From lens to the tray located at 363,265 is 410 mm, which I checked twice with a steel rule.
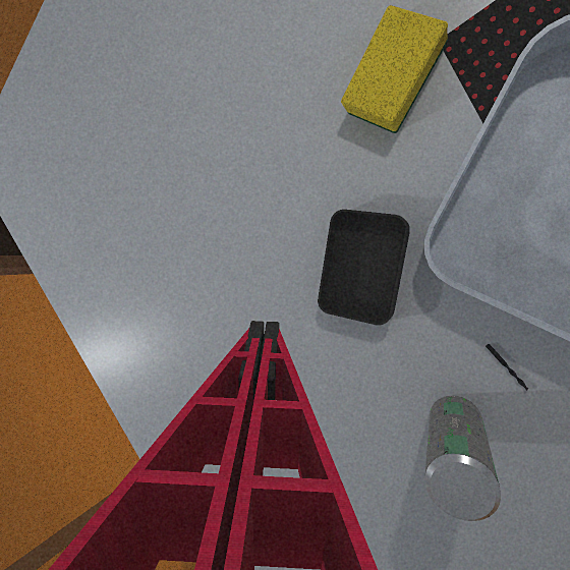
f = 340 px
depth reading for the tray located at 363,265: 410 mm.
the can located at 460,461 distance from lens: 262 mm.
